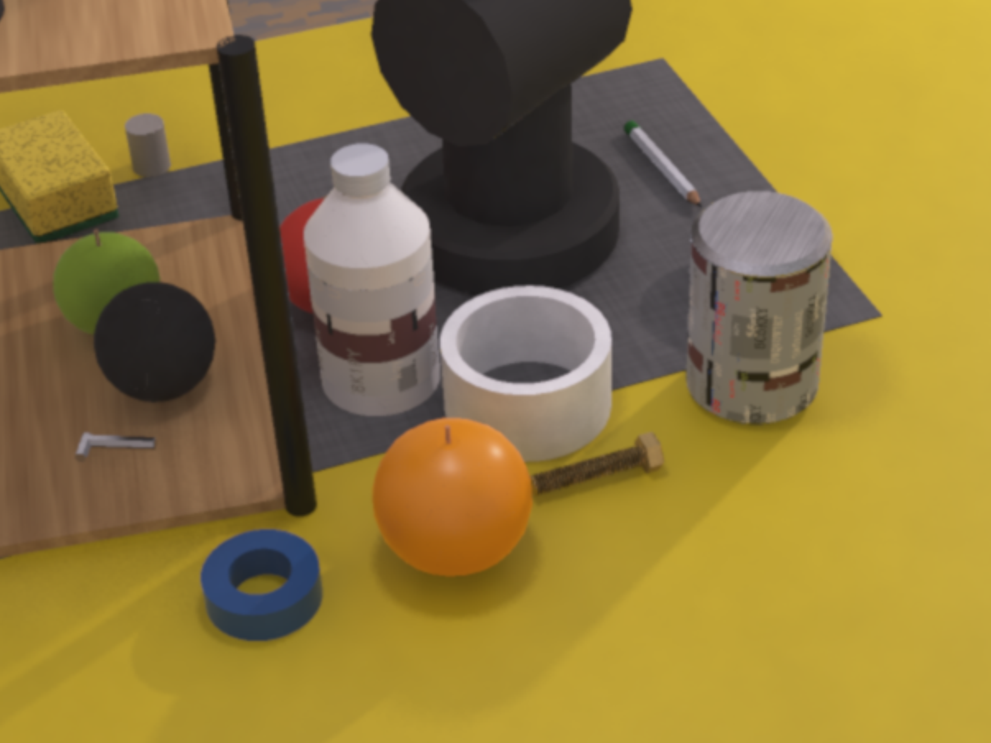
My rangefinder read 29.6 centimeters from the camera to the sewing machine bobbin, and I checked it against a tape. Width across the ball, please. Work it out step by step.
Depth ≈ 106.5 cm
Endpoints: (94, 341), (214, 341)
Size in pixels = 214 - 94 = 120 px
Focal length ≈ 1960 px
Real size = depth · size in pixels / focal length = 106.5 · 120 / 1960 = 6.5 cm
